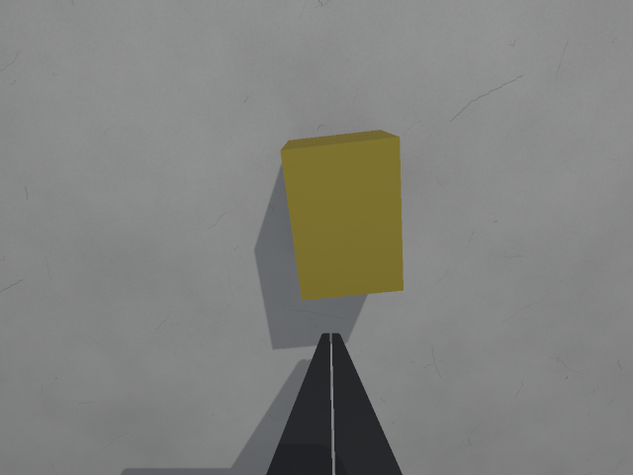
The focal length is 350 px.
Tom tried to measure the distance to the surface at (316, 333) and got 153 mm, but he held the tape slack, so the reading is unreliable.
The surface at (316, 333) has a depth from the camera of 151 mm.
